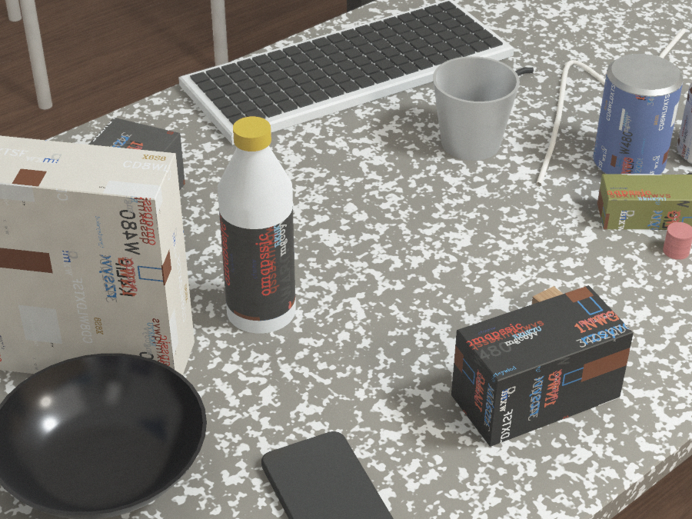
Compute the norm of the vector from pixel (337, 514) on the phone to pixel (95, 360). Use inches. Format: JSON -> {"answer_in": 9.4}
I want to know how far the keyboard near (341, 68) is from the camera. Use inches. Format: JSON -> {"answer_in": 56.6}
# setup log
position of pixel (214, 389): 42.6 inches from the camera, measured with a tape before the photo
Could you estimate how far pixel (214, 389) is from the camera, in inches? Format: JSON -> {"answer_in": 42.6}
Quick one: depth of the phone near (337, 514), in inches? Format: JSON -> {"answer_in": 38.2}
